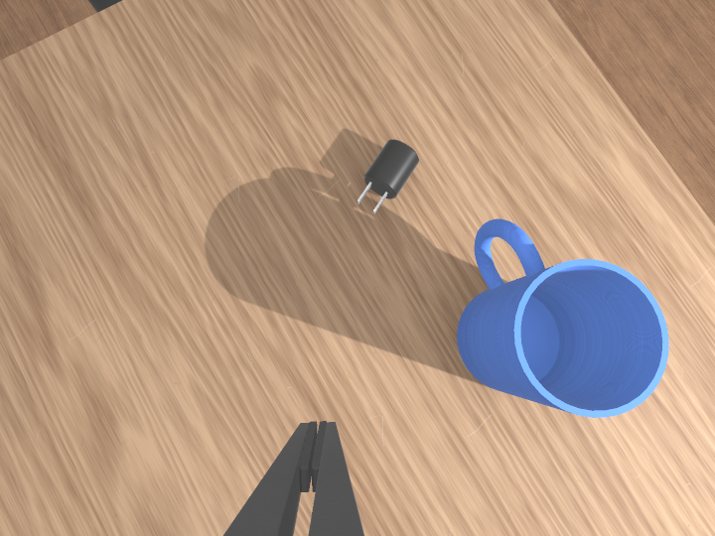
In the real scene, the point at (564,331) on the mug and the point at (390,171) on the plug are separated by 0.16 meters, point to point.
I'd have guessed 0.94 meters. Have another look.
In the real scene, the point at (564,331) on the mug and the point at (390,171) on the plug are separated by 0.16 meters, point to point.
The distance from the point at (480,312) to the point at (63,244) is 0.28 meters.
